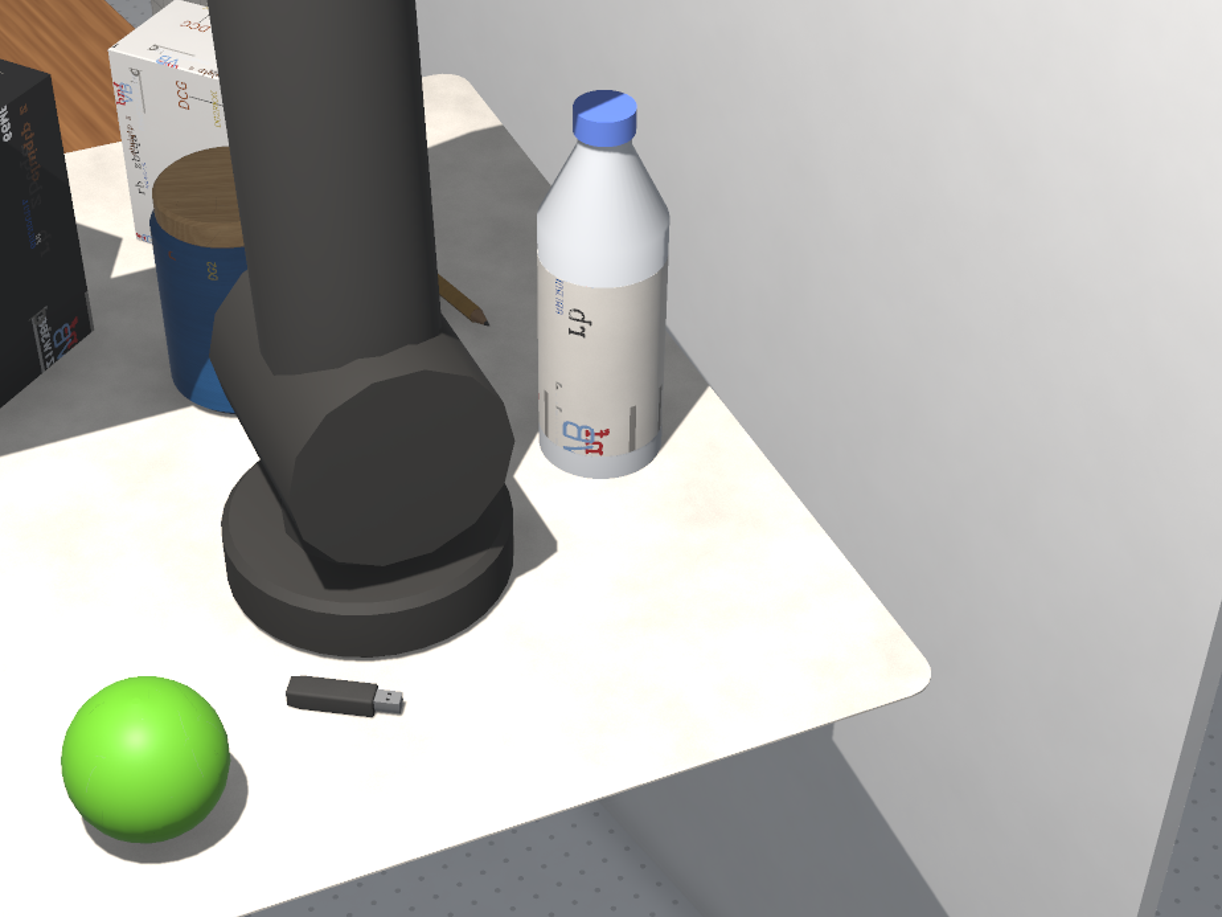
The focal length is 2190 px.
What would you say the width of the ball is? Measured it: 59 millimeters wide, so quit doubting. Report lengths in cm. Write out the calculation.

Physical size ≈ 5.9 cm (as stated)
Answer: 5.9 cm
